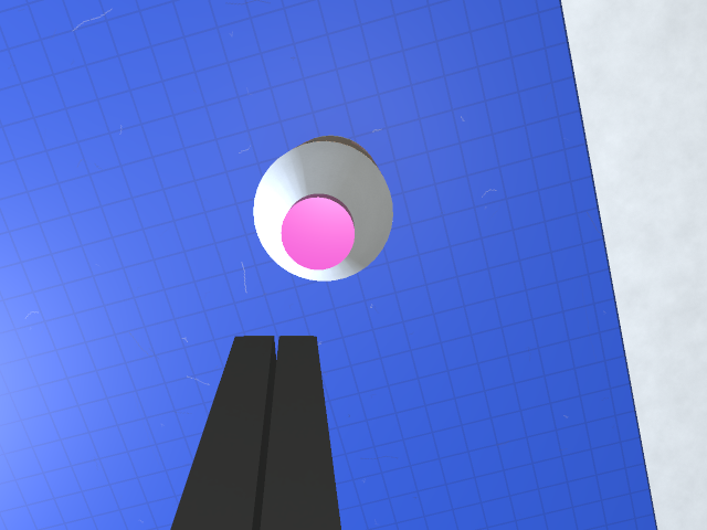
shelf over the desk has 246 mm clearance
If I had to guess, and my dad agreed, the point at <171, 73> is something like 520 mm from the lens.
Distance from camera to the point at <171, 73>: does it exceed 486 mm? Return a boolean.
False

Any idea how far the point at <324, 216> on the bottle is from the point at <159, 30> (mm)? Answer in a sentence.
Measured point to point, the point at <324, 216> on the bottle and the point at <159, 30> are 238 mm apart.

